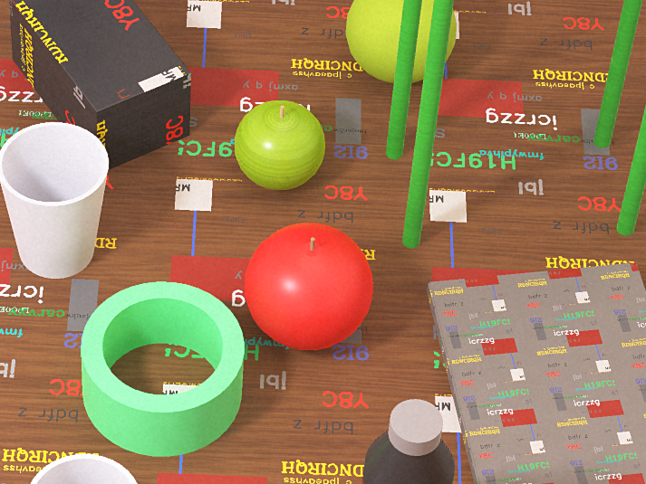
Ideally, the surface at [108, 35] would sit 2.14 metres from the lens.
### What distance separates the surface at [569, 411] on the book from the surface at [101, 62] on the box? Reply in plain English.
About 0.4 metres.

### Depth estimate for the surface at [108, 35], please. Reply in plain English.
1.63 metres or so.

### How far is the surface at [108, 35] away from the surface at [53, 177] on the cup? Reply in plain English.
0.12 metres

